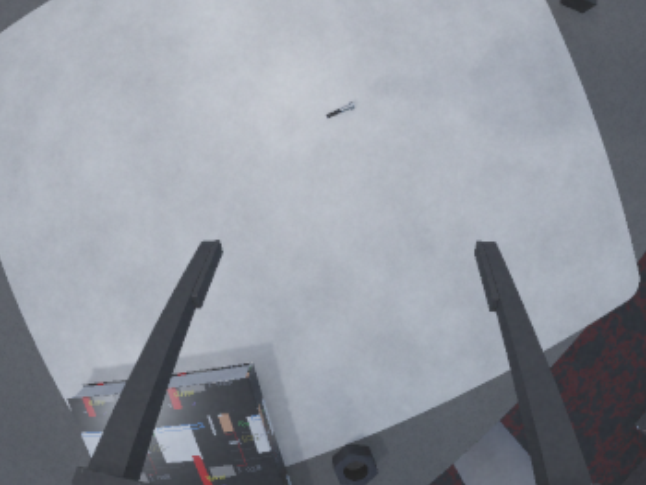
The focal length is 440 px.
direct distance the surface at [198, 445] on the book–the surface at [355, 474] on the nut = 5.1 in
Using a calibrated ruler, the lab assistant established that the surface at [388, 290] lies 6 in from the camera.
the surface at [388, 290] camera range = 6 in
